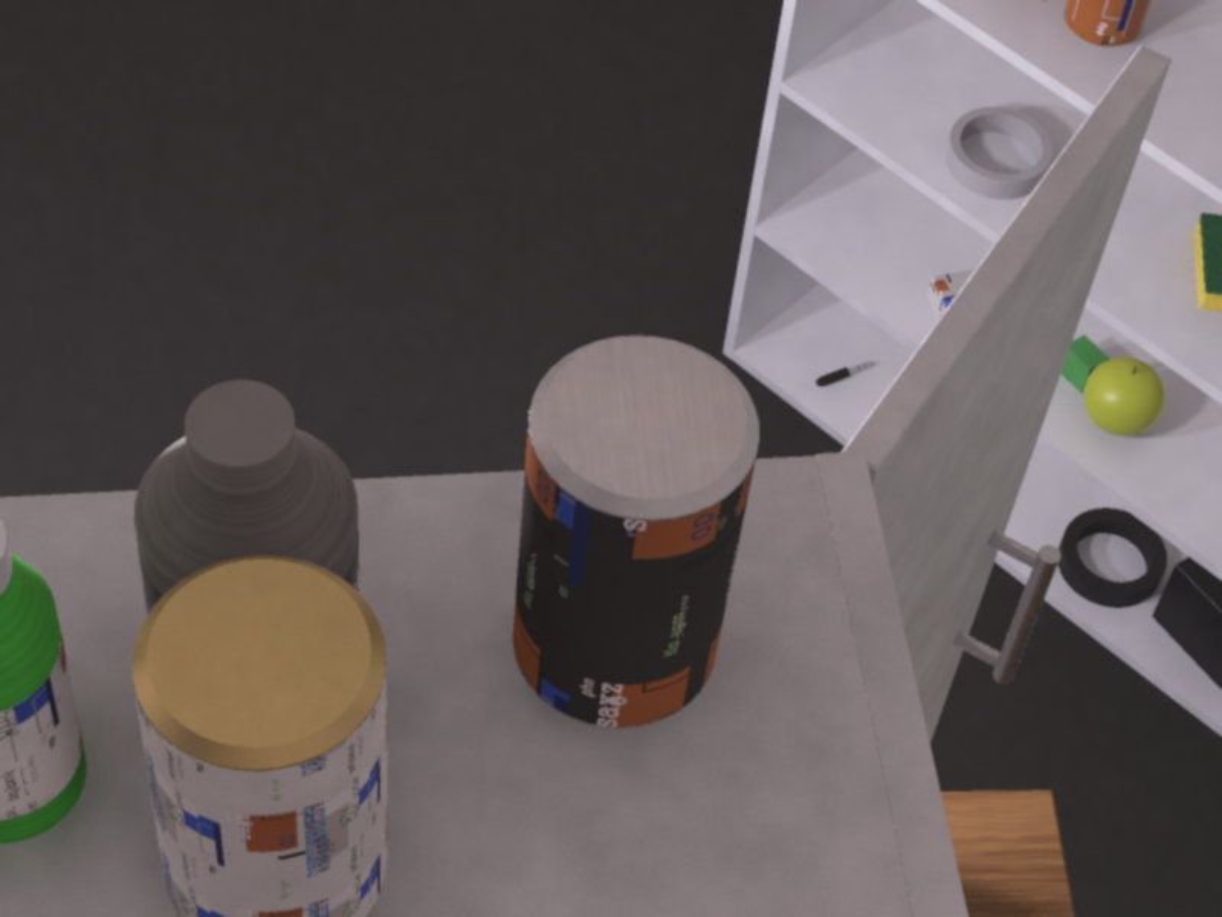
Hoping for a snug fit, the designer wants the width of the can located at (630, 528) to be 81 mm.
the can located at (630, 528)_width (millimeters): 64
